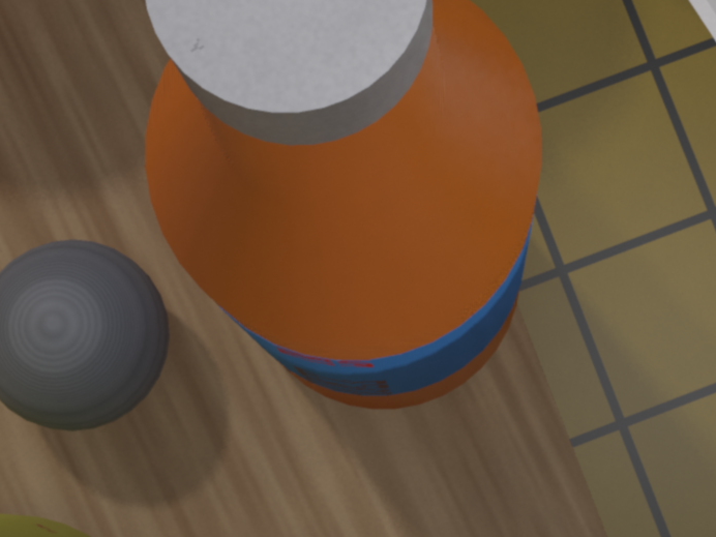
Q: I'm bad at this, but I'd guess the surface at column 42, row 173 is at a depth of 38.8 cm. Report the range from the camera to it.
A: 44.5 cm.
